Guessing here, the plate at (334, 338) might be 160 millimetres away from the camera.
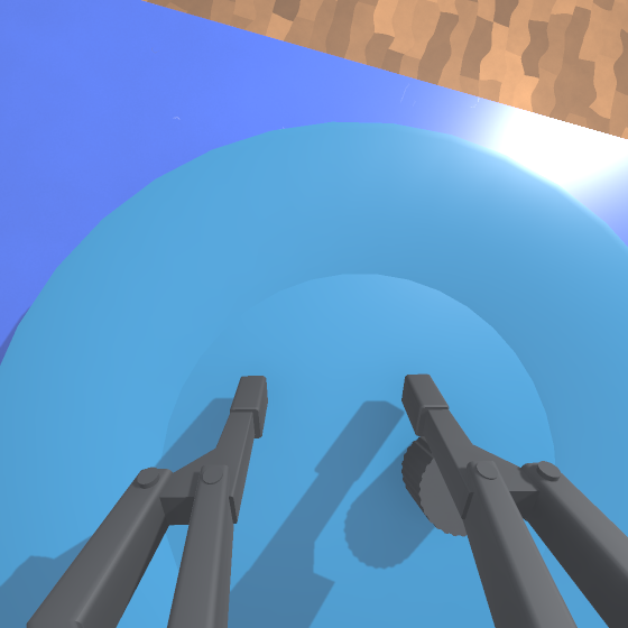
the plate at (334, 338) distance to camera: 123 millimetres
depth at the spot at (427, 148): 119 millimetres
